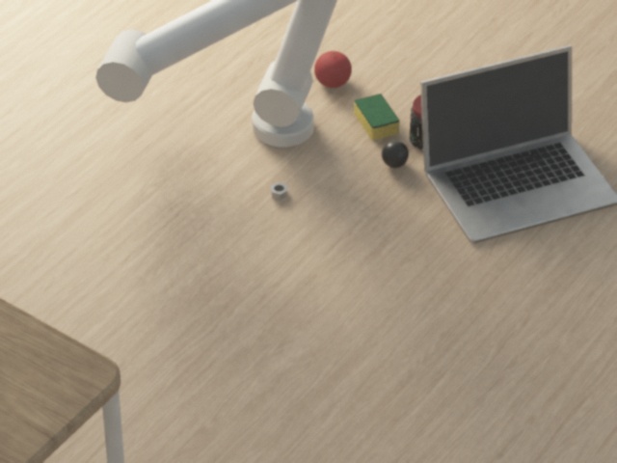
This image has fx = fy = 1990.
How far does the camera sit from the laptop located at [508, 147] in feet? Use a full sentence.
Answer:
The camera is separated from the laptop located at [508, 147] by 13.5 ft.
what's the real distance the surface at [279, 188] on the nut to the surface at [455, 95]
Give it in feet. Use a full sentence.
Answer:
Between the surface at [279, 188] on the nut and the surface at [455, 95], the distance is 1.3 ft.
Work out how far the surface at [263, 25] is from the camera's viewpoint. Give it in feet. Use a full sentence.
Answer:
The depth at the surface at [263, 25] is 14.5 ft.
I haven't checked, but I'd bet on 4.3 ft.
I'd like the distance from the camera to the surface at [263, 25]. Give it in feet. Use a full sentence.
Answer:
The depth at the surface at [263, 25] is 14.5 ft.
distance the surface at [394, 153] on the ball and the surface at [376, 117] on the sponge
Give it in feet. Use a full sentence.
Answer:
A straight line from the surface at [394, 153] on the ball to the surface at [376, 117] on the sponge would be 0.4 ft long.
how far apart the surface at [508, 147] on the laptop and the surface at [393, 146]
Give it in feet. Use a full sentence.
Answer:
The vector from the surface at [508, 147] on the laptop to the surface at [393, 146] has a length of 0.8 ft.
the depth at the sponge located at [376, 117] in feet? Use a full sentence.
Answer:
The camera is separated from the sponge located at [376, 117] by 13.6 ft.
